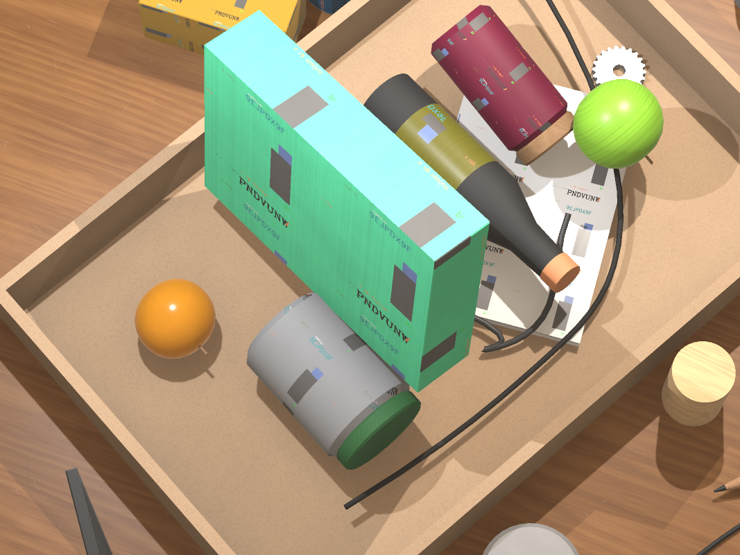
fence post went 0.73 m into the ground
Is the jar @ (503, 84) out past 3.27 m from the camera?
no

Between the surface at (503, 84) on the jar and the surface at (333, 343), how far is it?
0.27 m

